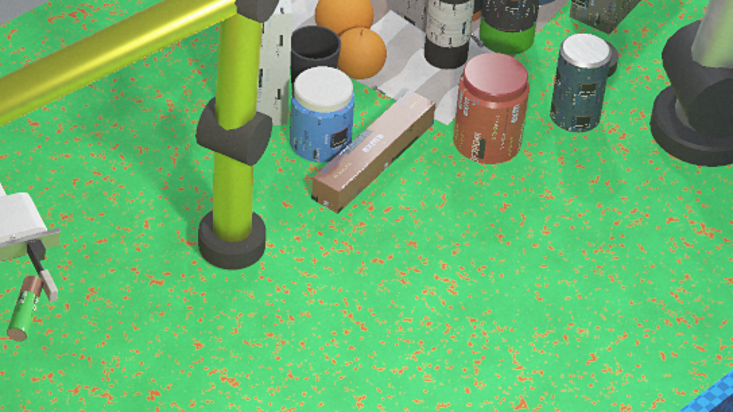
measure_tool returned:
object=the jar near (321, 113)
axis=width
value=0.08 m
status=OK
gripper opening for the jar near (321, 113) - 0.08 m
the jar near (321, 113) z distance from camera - 2.78 m
